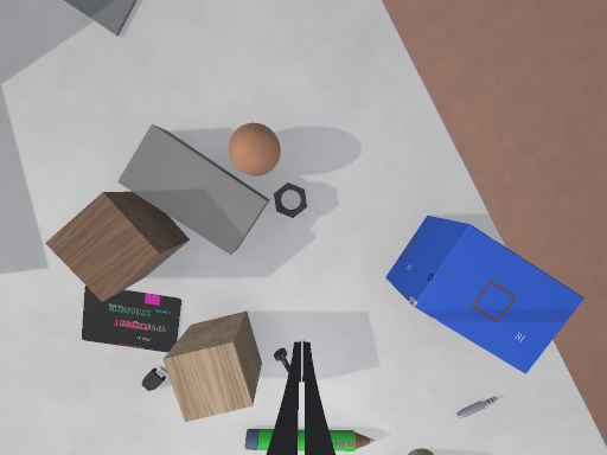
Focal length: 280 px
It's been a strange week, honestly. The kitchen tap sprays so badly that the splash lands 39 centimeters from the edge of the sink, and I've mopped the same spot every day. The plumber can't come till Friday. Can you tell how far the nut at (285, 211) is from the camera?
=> 23.2 centimeters.
